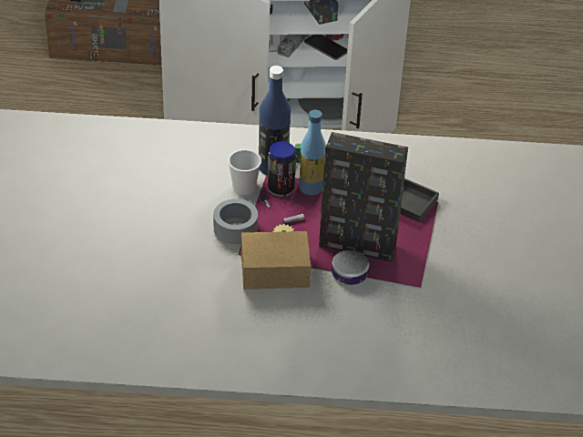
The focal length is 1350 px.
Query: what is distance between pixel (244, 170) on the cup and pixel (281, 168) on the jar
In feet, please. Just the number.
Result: 0.3
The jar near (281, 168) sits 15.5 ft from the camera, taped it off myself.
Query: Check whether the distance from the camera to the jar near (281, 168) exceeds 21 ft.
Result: Nope
